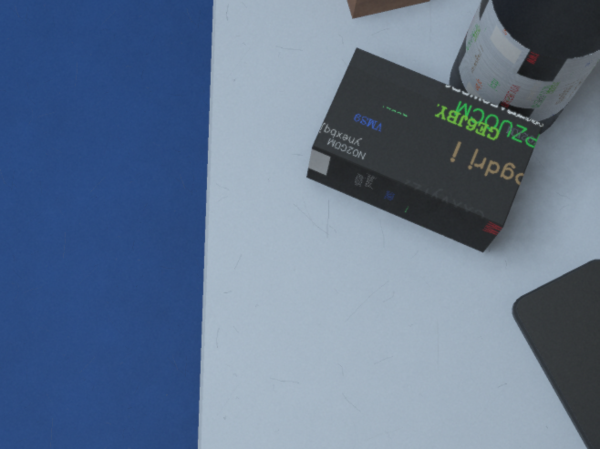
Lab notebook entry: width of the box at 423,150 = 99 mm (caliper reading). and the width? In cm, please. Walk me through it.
True span = 9.9 cm (given)
There's nothing to calculate: the width is 9.9 cm.
